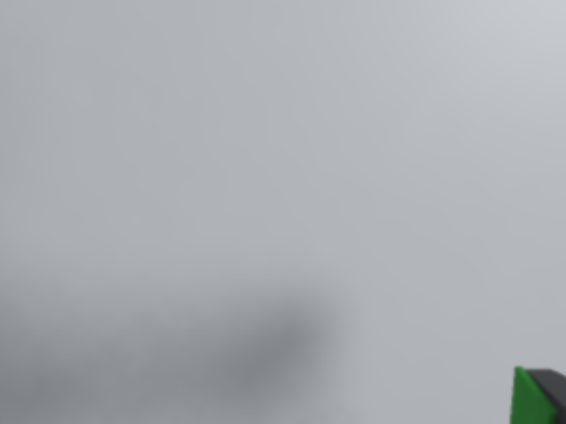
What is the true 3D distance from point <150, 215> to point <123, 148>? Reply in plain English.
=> The vector from point <150, 215> to point <123, 148> has a length of 1.9 cm.
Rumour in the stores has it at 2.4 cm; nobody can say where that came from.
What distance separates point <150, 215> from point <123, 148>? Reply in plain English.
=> Point <150, 215> and point <123, 148> are 1.9 cm apart.
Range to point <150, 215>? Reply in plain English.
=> Relative to the camera, point <150, 215> sits at a depth of 21.8 cm.
